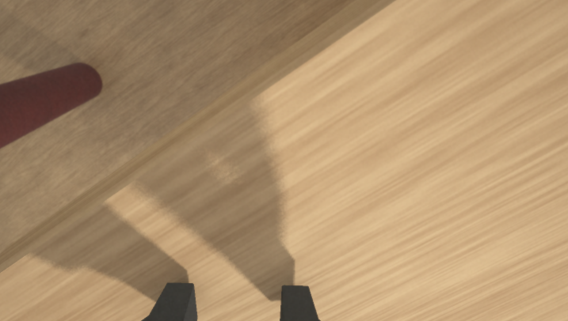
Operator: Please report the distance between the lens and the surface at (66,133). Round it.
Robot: 83 centimetres or so.
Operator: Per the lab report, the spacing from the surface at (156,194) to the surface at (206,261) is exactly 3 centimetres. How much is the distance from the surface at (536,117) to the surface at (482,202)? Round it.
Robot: I get 3 centimetres.
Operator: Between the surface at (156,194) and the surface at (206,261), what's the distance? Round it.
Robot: According to the information above, 3 centimetres.
